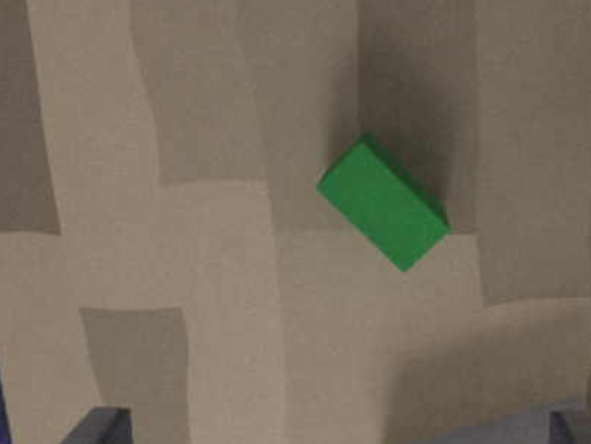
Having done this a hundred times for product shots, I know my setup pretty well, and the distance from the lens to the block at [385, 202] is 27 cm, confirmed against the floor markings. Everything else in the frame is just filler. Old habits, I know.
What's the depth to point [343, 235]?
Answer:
31.9 cm from the camera.
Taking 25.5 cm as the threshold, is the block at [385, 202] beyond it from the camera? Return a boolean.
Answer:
true
